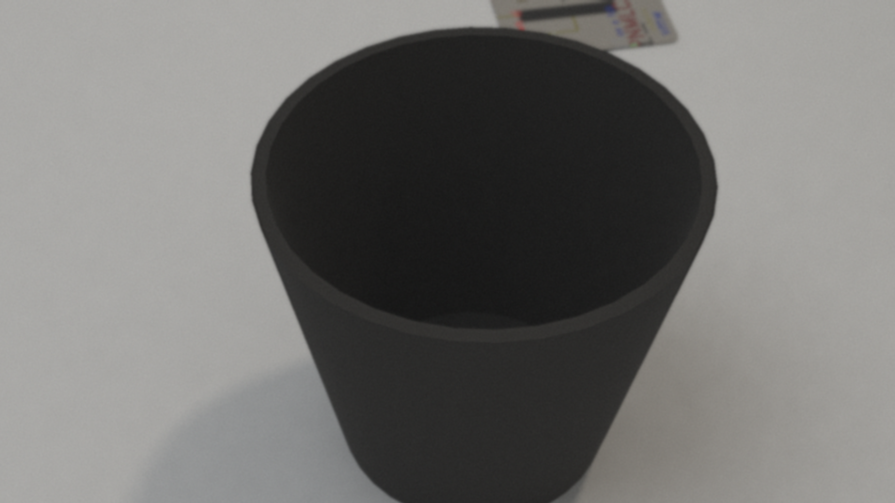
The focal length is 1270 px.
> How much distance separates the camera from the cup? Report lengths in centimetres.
approximately 30.8cm
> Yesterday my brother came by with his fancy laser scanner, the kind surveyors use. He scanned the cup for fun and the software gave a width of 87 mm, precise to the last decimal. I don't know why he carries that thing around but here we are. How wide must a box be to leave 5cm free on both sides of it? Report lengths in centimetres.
18.7cm
